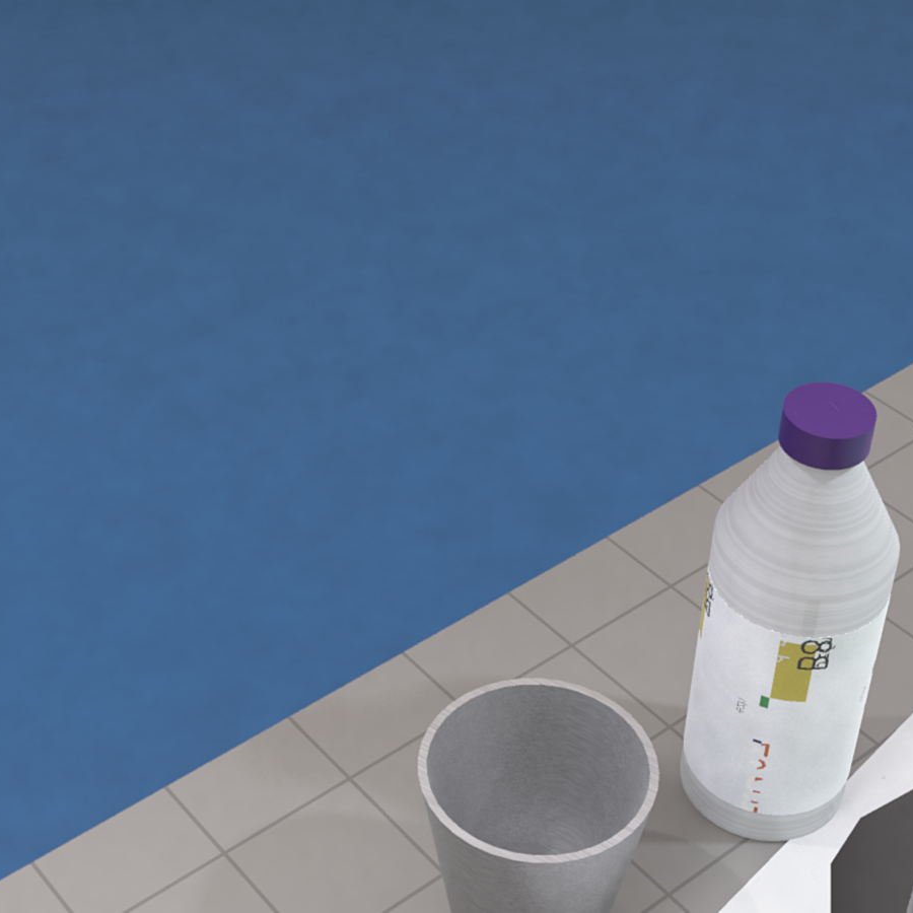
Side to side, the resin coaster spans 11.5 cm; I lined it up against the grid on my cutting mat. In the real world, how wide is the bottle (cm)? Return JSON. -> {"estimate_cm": 6.1}
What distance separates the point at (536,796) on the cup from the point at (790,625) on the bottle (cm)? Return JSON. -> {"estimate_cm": 11.9}
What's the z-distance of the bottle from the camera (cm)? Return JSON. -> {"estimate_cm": 60.5}
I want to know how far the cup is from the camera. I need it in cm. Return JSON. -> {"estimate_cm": 65.9}
